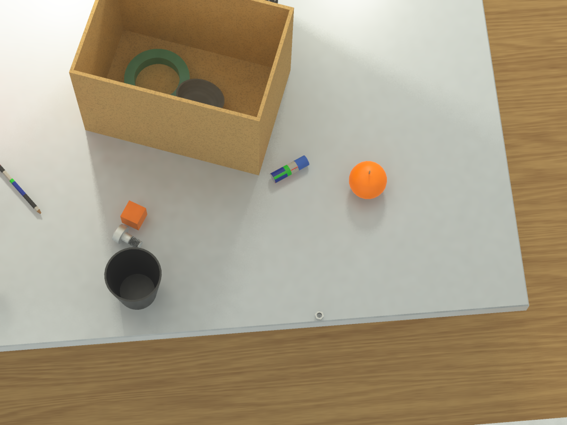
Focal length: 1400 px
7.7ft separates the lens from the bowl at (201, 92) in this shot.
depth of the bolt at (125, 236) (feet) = 7.4
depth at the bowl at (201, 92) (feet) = 7.7
